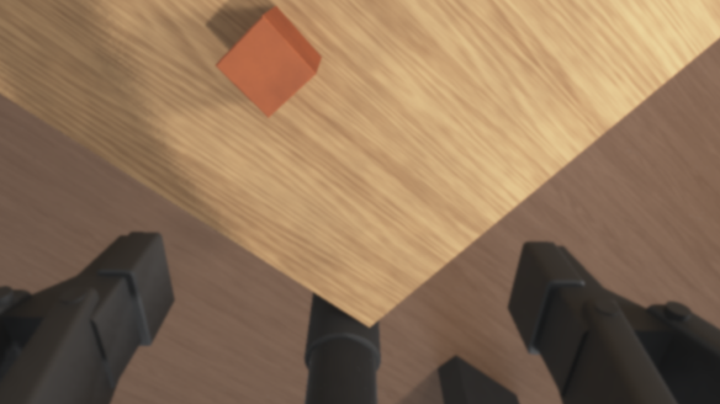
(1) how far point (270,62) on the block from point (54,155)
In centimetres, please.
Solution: 115.7 centimetres
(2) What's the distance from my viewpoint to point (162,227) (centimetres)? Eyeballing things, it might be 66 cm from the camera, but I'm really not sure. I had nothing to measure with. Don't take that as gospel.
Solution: 129.7 centimetres
